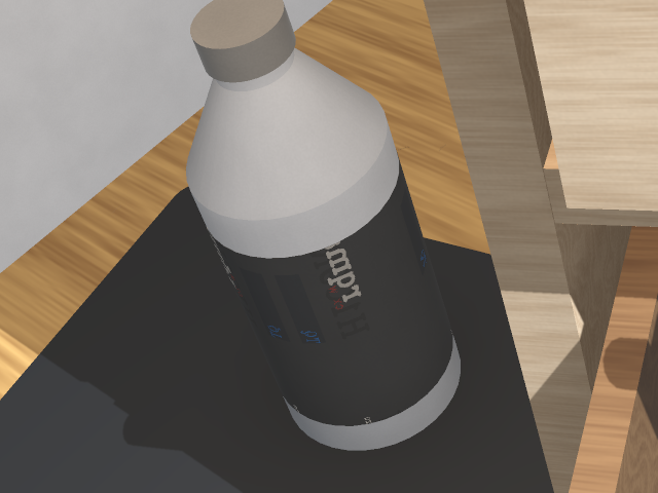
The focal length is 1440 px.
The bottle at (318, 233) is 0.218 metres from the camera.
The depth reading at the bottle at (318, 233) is 0.218 metres.
